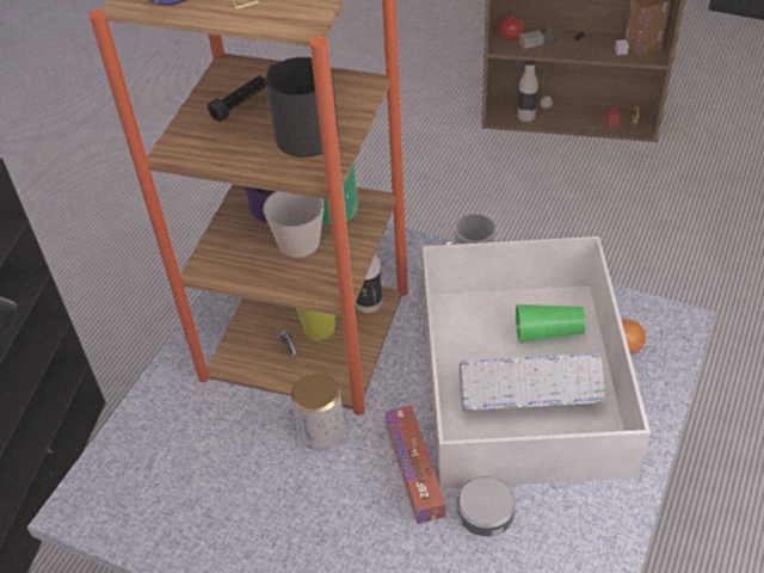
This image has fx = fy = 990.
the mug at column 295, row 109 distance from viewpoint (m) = 1.26
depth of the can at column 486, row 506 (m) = 1.44
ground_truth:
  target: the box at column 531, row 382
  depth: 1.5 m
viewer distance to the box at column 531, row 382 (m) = 1.5
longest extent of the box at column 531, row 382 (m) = 0.22
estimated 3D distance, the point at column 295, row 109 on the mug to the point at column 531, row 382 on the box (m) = 0.56
